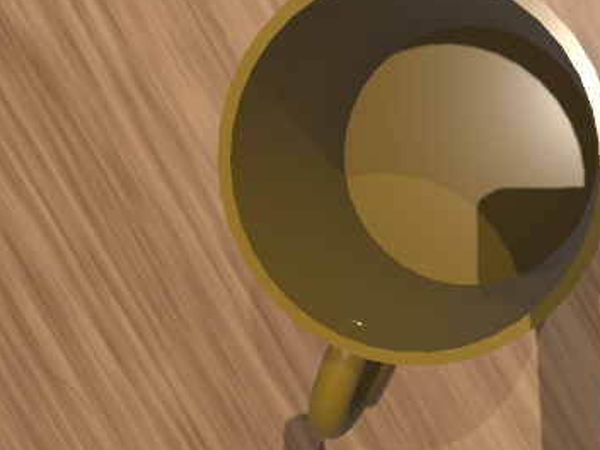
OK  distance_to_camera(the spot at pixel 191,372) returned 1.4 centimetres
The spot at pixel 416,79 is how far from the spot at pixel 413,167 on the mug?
Approx. 2.7 centimetres.
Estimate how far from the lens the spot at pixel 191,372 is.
It looks closer to 28.4 centimetres, so I'd double-check that 1.4 centimetres.
